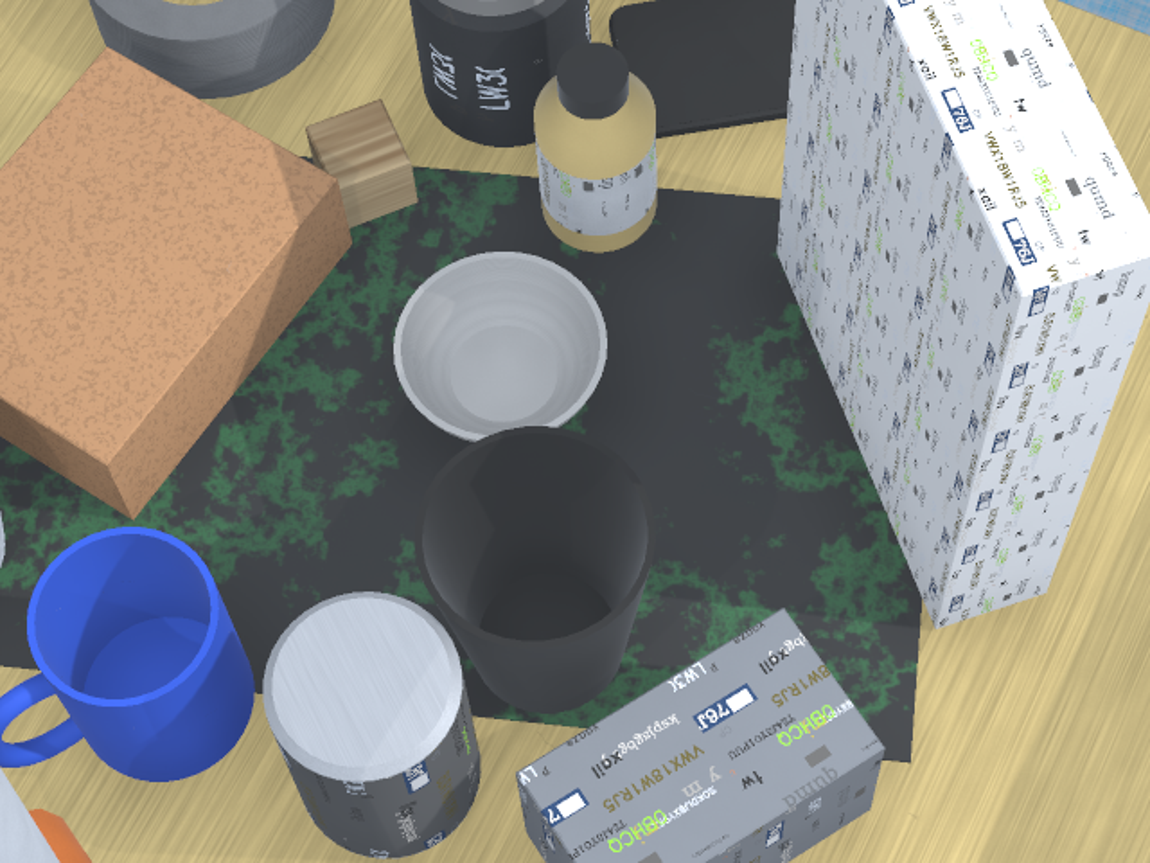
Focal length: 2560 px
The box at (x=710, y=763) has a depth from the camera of 96 centimeters.
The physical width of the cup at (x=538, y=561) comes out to 9 centimeters.
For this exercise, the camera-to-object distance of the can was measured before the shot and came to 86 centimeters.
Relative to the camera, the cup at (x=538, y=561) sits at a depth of 98 centimeters.
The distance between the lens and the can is 86 centimeters.
